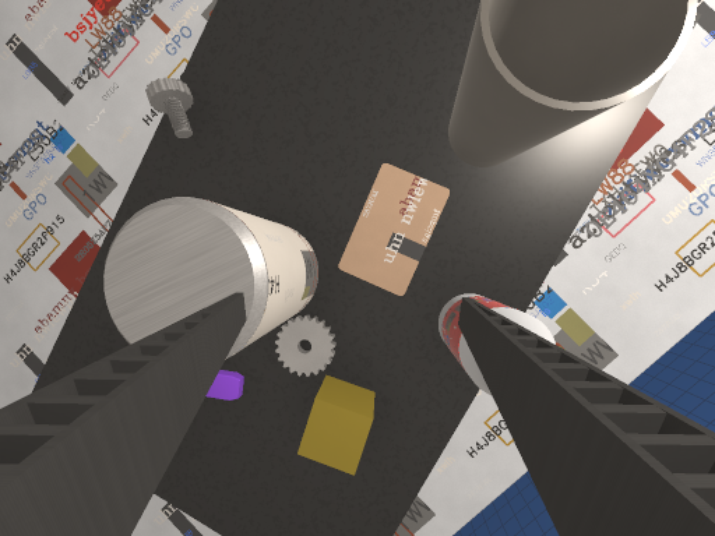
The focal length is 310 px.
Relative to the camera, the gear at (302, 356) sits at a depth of 230 mm.
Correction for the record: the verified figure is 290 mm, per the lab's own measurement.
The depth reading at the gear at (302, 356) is 290 mm.
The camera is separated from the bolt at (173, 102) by 277 mm.
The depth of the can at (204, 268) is 159 mm.
